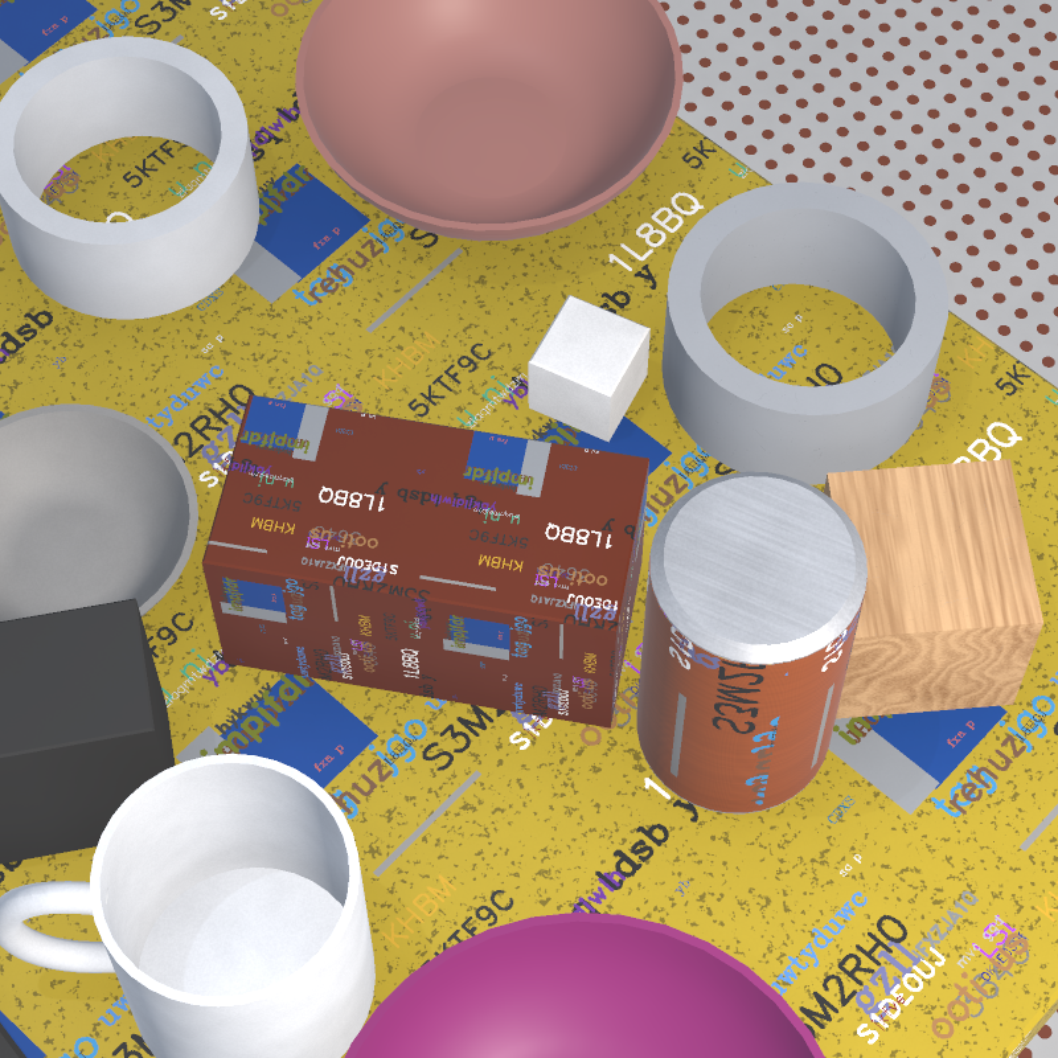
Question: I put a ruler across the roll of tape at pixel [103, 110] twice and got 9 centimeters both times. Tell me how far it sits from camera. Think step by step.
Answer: Actual span ≈ 9.0 cm (as stated)
Edges: (0, 203), (251, 153)
Span in pixels = √((251 - 0)² + (203 - 153)²) = 256 px
Focal length ≈ 2630 px
Depth = focal length · actual span / span in pixels = 2630 · 9.0 / 256 = 92.5 cm
